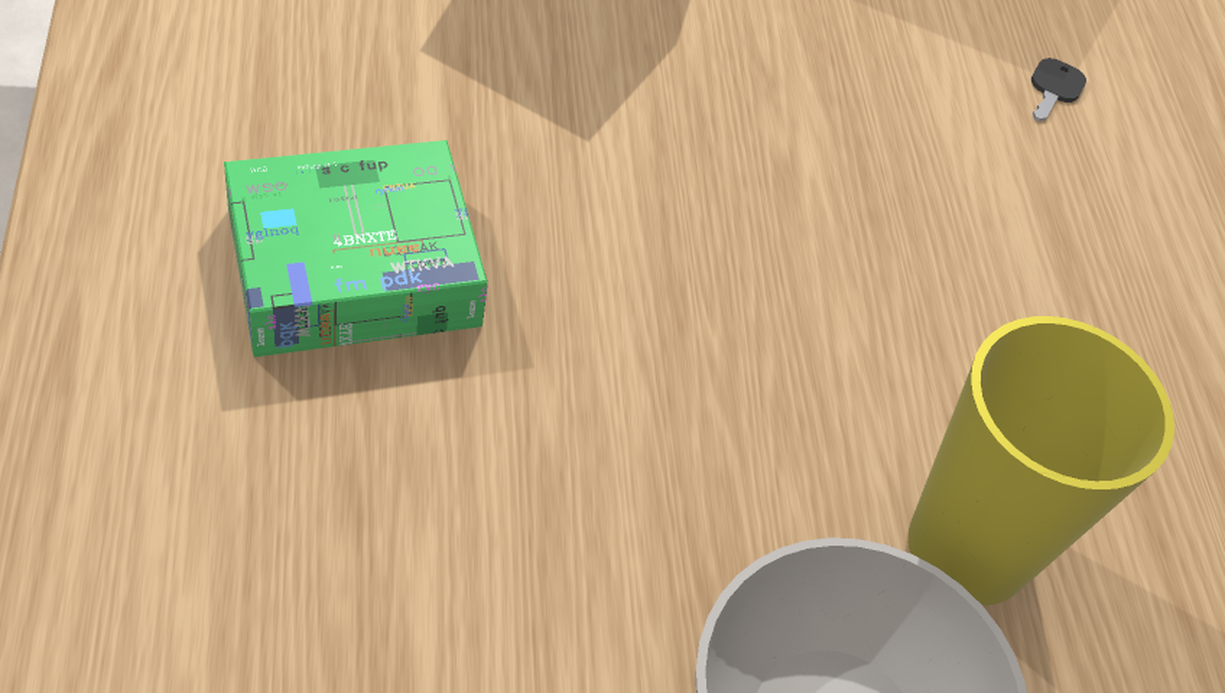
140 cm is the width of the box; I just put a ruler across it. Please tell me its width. That 140 cm doesn't fit this picture. I'd estimate 8.8 cm.
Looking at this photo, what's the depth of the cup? about 52.3 cm
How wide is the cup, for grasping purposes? about 5.7 cm
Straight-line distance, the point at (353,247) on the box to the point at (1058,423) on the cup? about 26.3 cm
